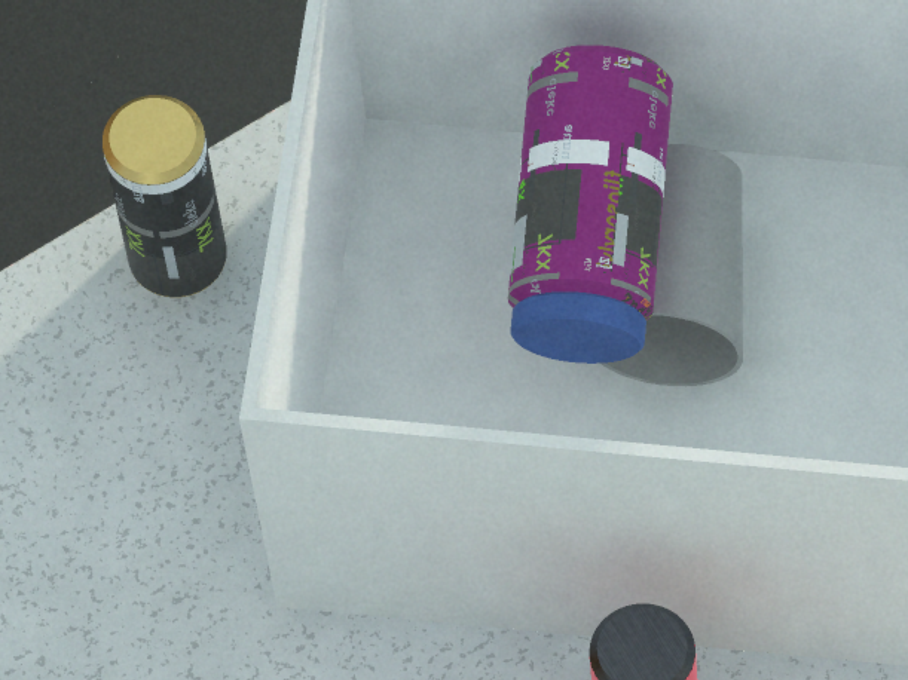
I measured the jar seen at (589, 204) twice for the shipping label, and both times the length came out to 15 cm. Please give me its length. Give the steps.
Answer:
True span ≈ 15.0 cm (from the question)
No estimate is needed, so the answer is 15.0 cm.
